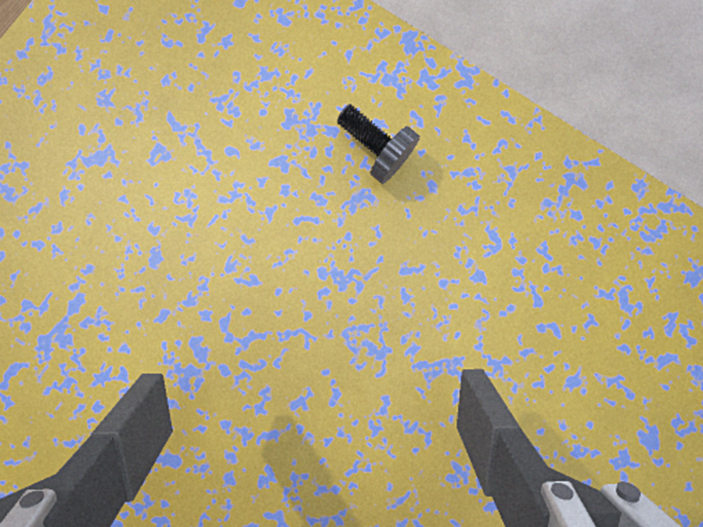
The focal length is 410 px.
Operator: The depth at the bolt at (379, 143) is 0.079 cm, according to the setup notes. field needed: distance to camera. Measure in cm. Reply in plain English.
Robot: I think there's been a mix-up: it looks like 20.2 cm, not 0.079 cm.
